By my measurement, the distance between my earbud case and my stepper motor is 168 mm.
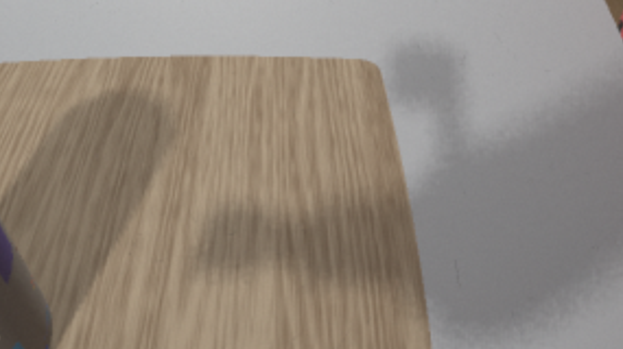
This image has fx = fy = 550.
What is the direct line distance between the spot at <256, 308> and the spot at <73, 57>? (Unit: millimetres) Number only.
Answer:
234
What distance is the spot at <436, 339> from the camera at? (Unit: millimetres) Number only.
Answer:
235
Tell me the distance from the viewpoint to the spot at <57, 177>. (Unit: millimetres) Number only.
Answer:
277
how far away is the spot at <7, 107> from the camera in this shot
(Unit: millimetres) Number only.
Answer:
313
